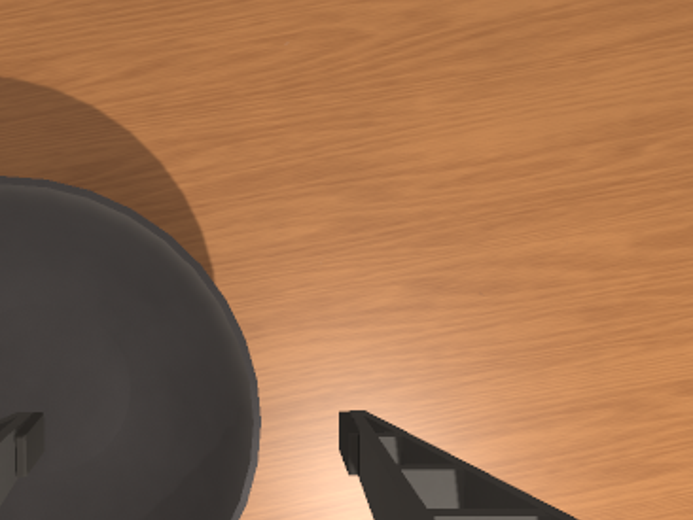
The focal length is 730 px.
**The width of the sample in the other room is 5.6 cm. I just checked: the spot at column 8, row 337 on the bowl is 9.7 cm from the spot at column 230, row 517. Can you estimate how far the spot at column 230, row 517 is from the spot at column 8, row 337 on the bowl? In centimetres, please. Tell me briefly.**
The stated value is 9.7 cm.

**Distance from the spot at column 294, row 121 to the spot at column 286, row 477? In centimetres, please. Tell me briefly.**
12.6 cm

